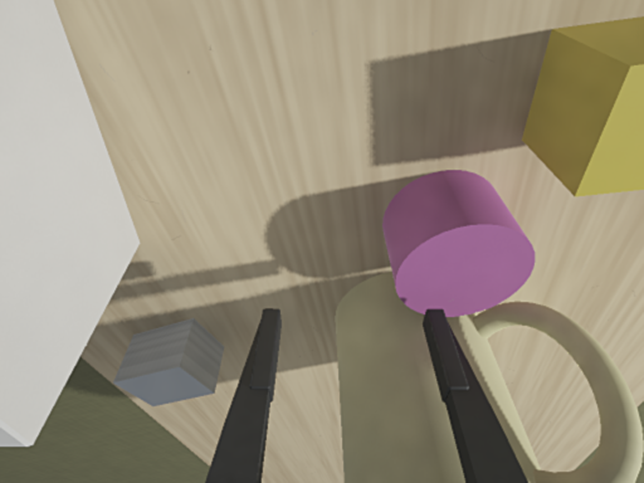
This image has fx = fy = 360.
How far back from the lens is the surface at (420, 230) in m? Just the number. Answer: 0.12
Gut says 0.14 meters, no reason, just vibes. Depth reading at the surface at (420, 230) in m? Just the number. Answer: 0.12
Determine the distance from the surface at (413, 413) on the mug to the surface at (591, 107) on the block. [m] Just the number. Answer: 0.1
